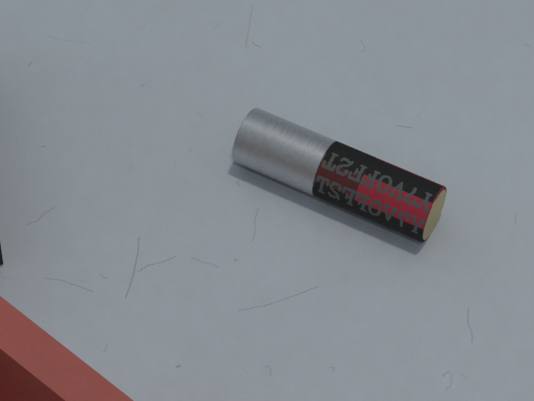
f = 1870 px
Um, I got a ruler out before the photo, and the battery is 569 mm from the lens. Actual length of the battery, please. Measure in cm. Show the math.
Depth ≈ 56.9 cm, as given
Edges: (238, 132), (439, 216)
Apparent size = √((439 − 238)² + (216 − 132)²) = 218 px
Real size = depth × apparent size / focal length = 56.9 × 218 / 1870 = 6.6 cm
